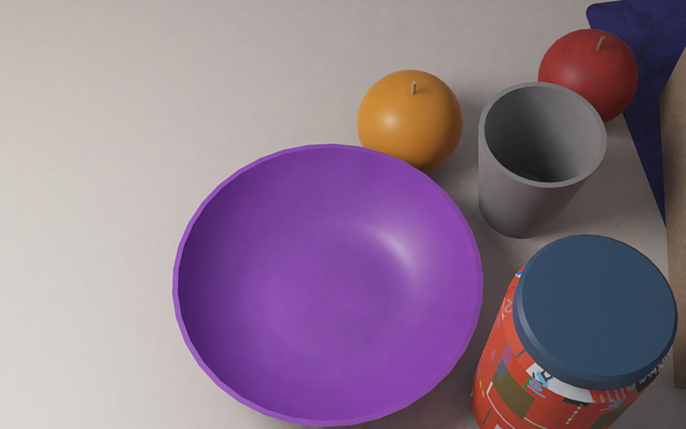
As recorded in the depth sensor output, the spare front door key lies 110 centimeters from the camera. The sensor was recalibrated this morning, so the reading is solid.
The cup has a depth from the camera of 54 centimeters.
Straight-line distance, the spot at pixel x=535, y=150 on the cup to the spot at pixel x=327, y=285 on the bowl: 15 centimeters.
